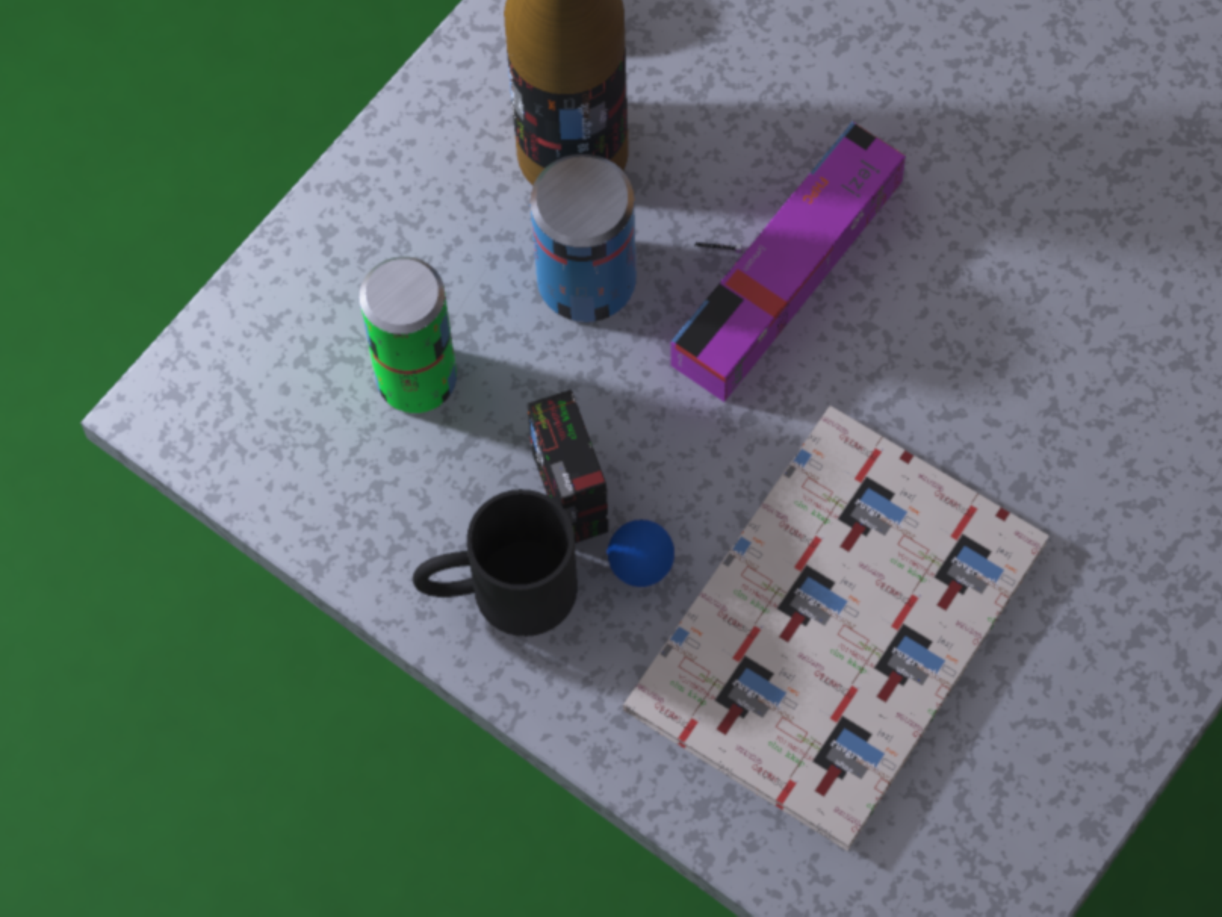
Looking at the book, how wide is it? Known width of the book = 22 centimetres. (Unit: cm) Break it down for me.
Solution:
Physical size ≈ 22.0 cm, as given
Answer: 22.0 cm
